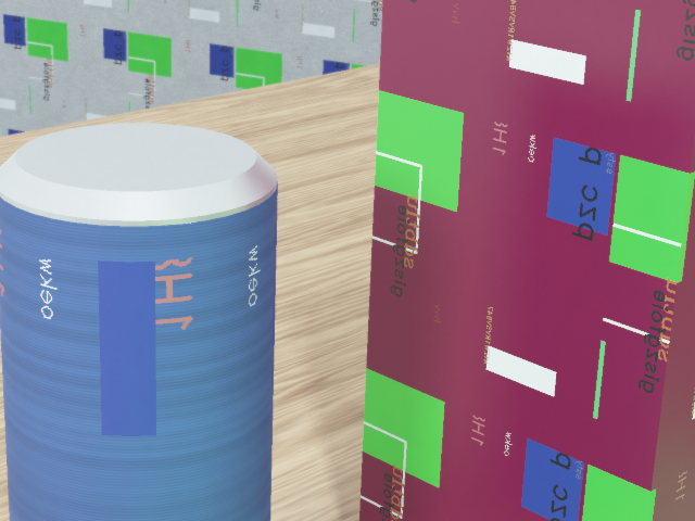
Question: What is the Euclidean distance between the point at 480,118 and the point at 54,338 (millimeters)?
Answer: 108 mm

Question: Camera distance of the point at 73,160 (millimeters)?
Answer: 279 mm

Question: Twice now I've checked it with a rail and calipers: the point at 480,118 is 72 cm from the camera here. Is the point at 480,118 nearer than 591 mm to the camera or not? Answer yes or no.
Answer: no

